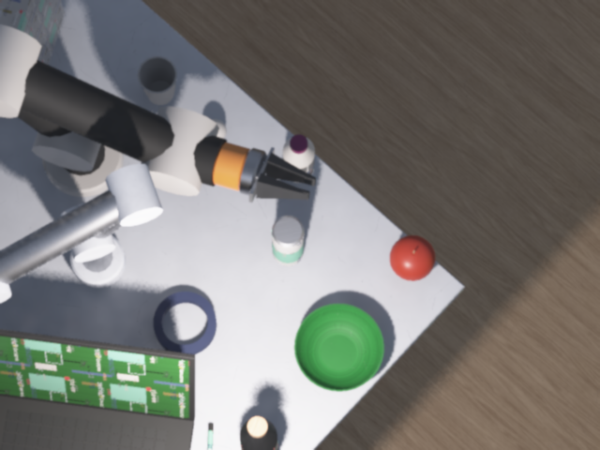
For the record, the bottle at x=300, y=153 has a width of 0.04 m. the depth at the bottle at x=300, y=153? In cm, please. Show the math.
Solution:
True size ~ 4.0 cm (from the question)
Edge pixels: (285, 142), (314, 159)
Apparent size = sqrt((314 - 285)**2 + (159 - 142)**2) = 34 px
Focal length ~ 2030 px
Depth = focal length * true size / apparent size = 2030 * 4.0 / 34 = 238.8 cm
